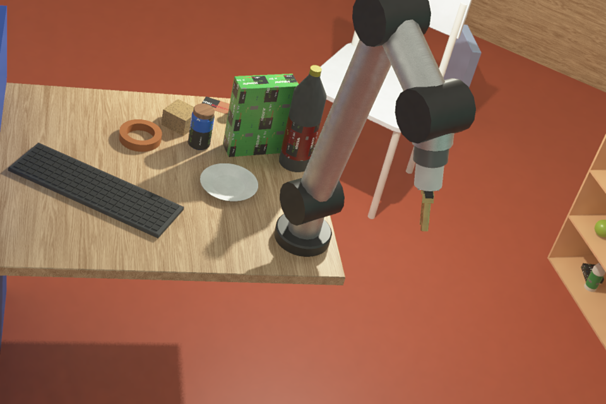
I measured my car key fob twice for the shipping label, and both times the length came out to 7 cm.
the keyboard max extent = 43 cm.
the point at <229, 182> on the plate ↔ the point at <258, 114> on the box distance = 20 cm.
